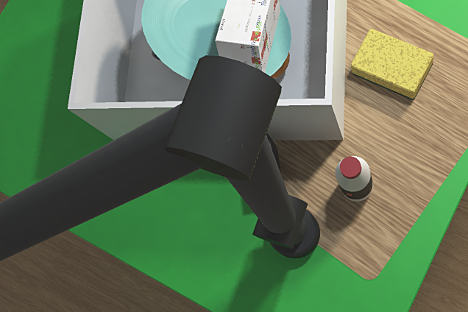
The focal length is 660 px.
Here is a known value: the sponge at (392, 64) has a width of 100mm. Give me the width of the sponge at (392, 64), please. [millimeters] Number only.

100

